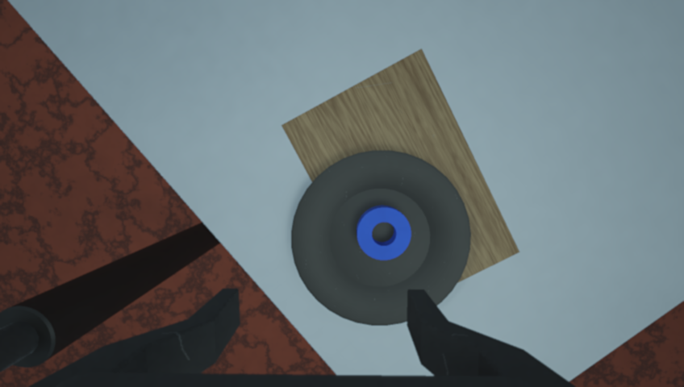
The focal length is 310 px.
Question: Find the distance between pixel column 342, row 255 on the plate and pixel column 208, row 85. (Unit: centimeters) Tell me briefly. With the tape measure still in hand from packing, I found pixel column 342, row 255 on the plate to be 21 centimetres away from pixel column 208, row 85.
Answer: You said it's 21 centimetres.

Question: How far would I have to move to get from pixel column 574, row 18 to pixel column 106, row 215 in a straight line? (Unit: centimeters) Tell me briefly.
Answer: 103.5 centimetres

